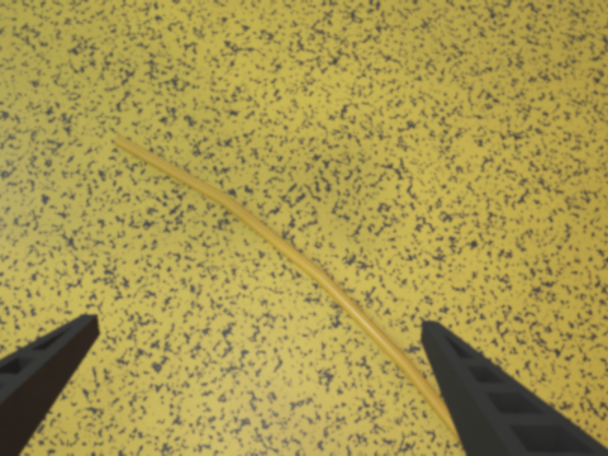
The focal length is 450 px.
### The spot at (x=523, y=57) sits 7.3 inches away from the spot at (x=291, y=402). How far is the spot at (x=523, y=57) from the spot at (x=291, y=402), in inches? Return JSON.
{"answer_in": 7.3}

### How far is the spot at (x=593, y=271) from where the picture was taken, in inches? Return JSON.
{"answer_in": 7.4}

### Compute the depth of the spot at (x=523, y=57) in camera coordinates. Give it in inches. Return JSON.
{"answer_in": 8.3}

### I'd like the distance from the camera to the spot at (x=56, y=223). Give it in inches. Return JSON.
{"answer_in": 7}

